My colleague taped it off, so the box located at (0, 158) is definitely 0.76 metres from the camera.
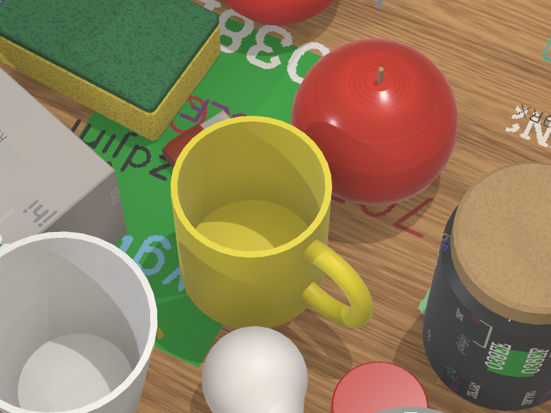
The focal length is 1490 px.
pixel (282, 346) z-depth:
0.741 metres
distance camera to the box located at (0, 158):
0.76 metres
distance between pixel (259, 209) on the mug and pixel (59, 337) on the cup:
0.131 metres
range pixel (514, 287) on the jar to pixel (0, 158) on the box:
0.271 metres
